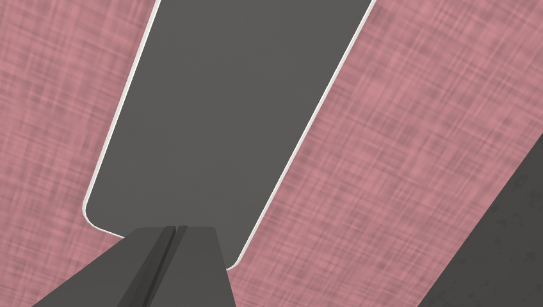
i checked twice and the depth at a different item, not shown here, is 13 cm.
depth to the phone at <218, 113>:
17 cm
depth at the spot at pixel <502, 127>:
19 cm
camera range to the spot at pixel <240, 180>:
18 cm
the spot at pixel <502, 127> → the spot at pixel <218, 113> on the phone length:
13 cm
